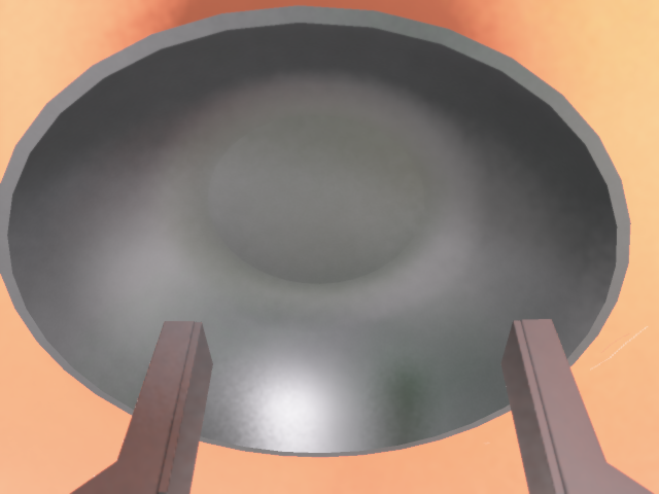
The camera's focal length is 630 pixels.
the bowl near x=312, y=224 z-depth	19 cm
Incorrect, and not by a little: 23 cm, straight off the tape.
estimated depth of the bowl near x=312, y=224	23 cm
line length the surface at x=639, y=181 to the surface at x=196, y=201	16 cm
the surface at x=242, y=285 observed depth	25 cm
